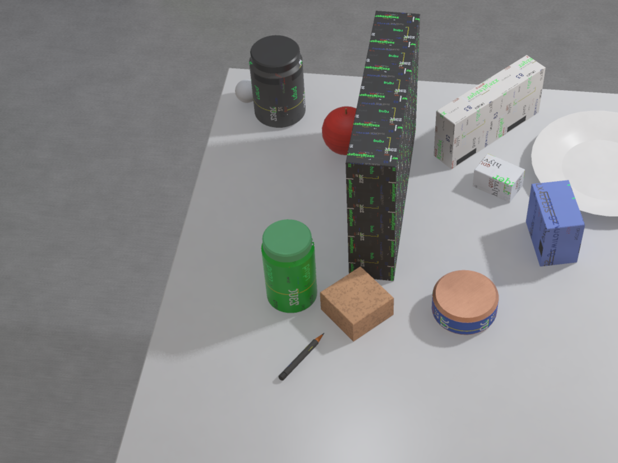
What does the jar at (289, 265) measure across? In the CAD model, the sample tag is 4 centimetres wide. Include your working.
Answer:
Distance ≈ 139.3 cm
Opposite edges: (263, 268), (315, 264)
Span in pixels = sqrt((315 - 263)^2 + (268 - 264)^2) = 52 px
Focal length ≈ 1110 px
Actual span = distance * span in pixels / focal length = 139.3 * 52 / 1110 = 6.5 cm
